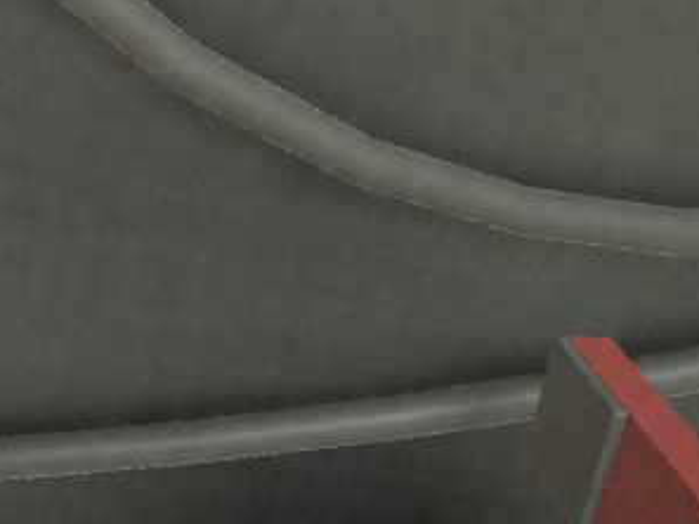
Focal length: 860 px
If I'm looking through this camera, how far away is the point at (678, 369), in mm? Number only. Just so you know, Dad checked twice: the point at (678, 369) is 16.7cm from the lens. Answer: 167
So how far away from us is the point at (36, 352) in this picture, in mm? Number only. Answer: 145
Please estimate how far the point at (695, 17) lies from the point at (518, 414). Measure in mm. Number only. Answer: 70
